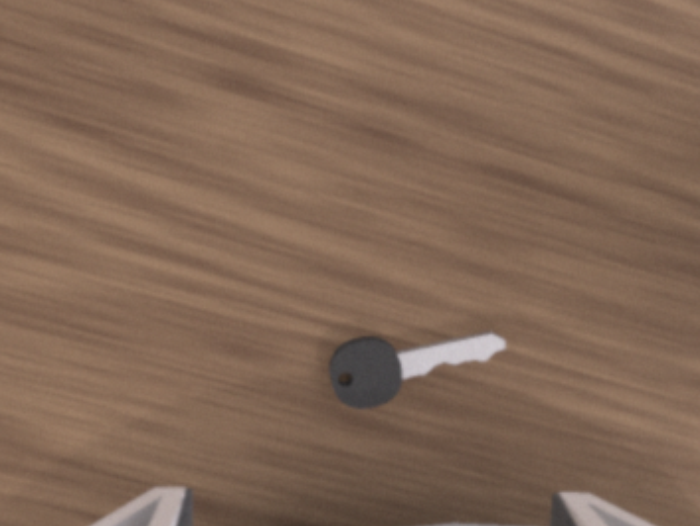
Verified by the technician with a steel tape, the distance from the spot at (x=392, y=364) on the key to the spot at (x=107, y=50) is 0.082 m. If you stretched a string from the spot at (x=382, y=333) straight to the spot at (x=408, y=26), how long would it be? Approximately 0.06 m.
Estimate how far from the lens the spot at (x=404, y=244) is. Approximately 0.188 m.
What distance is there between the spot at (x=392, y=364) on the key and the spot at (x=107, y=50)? 0.082 m.
